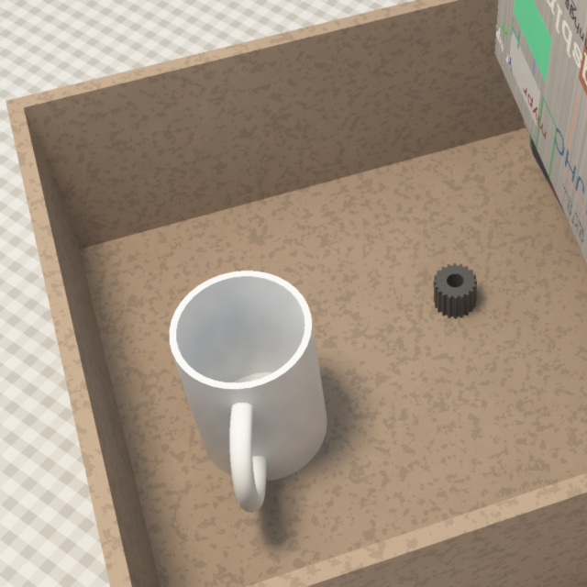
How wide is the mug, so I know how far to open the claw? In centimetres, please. about 6.4 centimeters
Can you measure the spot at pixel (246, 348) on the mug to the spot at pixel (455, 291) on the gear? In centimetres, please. about 11.8 centimeters
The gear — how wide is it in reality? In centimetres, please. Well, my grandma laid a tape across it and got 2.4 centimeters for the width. 2.4 centimeters
